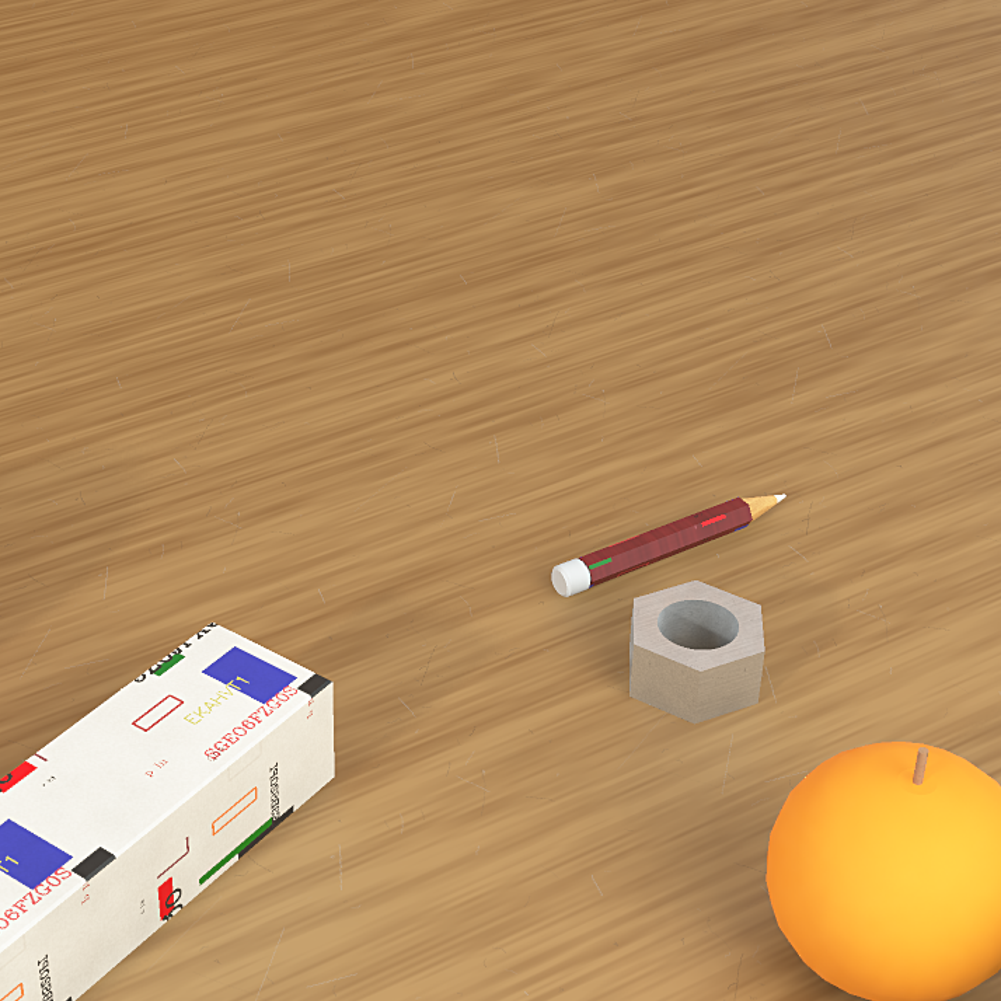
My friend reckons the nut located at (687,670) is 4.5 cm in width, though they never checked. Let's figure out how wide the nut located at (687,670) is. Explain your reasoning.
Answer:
Depth ~ 63.7 cm
Endpoints: (630, 651), (764, 651)
Size in pixels = 764 - 630 = 134 px
Focal length ~ 2160 px
Real size = depth * size in pixels / focal length = 63.7 * 134 / 2160 = 4.0 cm
